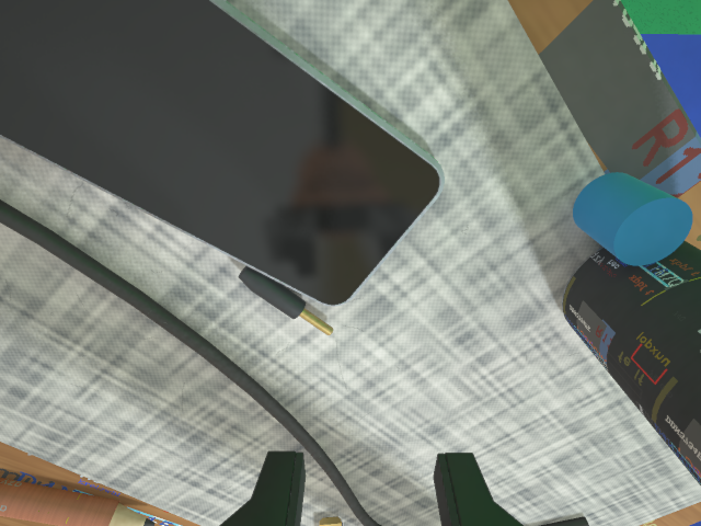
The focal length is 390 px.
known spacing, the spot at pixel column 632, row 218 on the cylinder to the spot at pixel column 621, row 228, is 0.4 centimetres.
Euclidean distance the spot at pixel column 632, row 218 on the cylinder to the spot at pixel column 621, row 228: 0.4 centimetres
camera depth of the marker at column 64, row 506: 21 centimetres
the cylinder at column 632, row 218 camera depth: 11.9 centimetres
